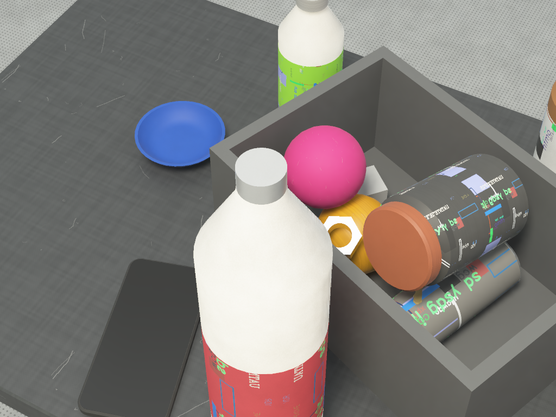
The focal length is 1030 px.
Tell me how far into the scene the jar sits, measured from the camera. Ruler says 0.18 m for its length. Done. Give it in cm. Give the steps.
Physical span = 18.0 cm (from the question)
Edges: (371, 262), (521, 183)
Span in the image = sqrt((521 - 371)^2 + (262 - 183)^2) = 170 px
Depth = focal length * physical span / span in the image = 1030 * 18.0 / 170 = 109.1 cm
